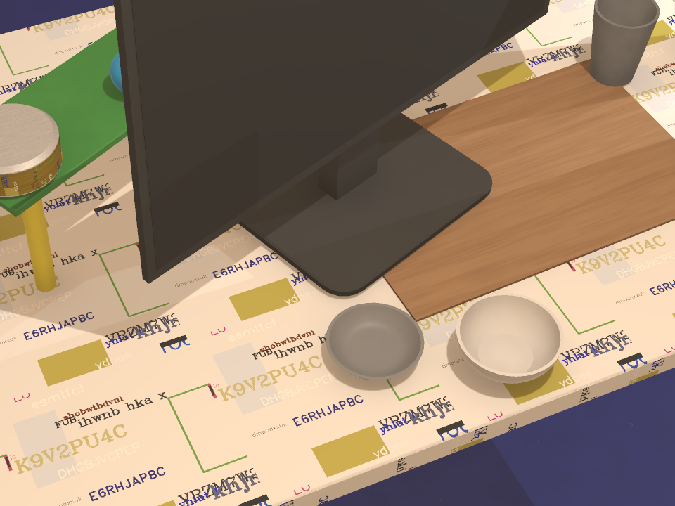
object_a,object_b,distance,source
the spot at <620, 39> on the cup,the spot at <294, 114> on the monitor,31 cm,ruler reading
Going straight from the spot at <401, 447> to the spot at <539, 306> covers 13.5 cm.
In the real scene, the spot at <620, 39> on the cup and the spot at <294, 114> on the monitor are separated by 31 cm, point to point.
